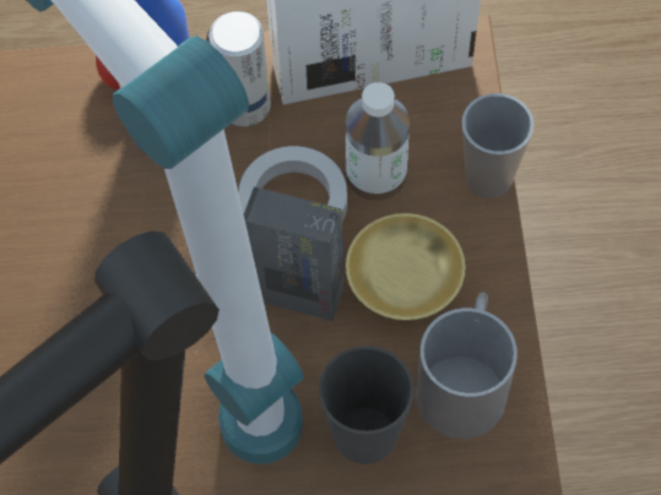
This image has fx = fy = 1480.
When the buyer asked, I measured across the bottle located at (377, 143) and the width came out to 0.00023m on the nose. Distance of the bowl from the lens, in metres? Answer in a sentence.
Its depth is about 1.48m.
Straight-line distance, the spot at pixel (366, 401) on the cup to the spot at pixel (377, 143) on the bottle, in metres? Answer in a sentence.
It's about 0.25m.
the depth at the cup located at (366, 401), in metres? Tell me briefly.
1.4m from the camera.
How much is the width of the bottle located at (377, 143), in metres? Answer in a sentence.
Roughly 0.06m. The 0.00023m figure must have the wrong number or unit.
